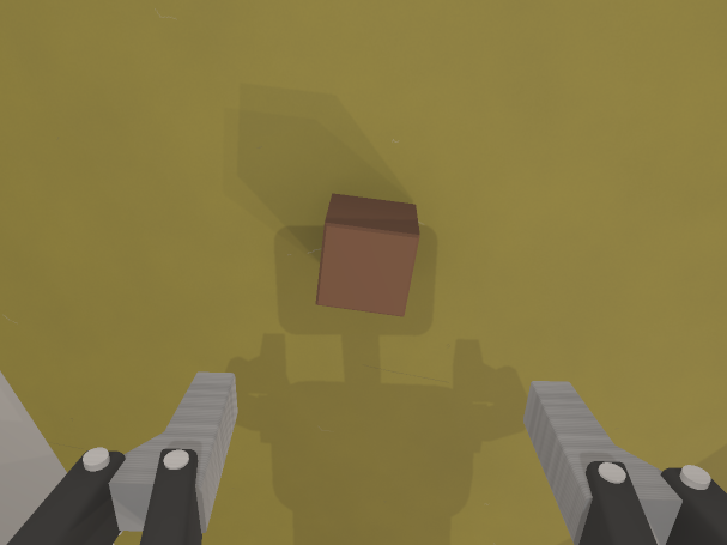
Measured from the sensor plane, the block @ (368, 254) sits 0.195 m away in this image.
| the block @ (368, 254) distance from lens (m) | 0.195 |
